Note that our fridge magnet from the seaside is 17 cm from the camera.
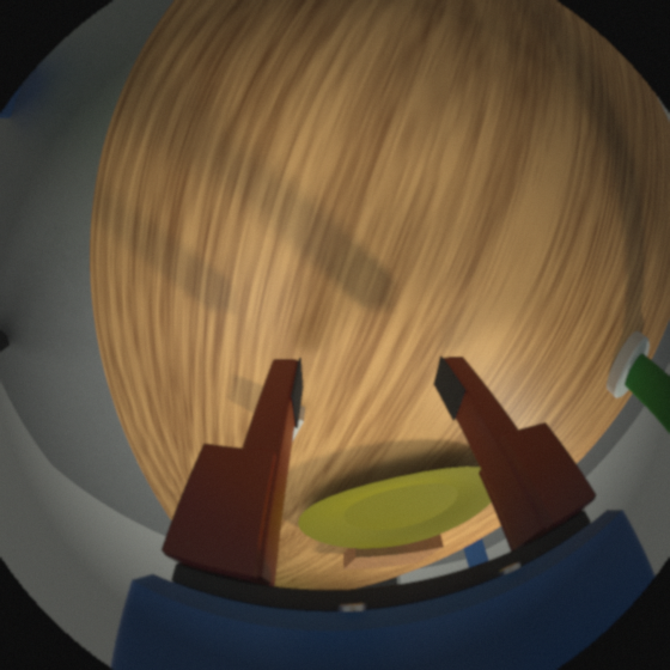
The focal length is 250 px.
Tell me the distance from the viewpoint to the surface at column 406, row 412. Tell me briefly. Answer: 16.8 cm from the camera.
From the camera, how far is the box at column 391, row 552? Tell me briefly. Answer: About 28.2 cm from the camera.
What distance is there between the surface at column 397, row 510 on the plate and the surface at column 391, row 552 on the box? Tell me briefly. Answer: About 13.8 cm.
